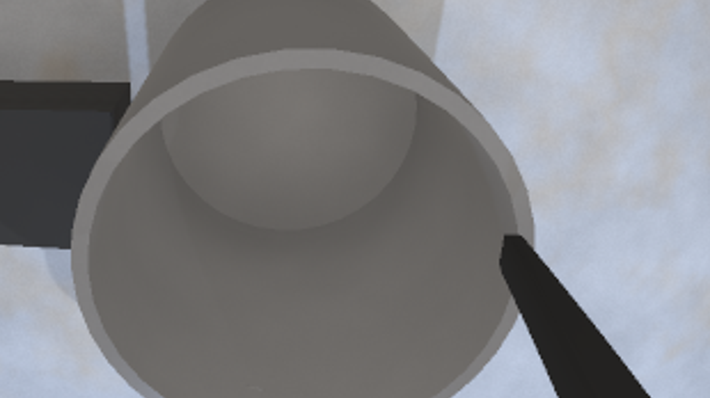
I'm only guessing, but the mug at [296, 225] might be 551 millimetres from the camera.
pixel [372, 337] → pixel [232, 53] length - 80 millimetres
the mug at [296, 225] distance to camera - 207 millimetres
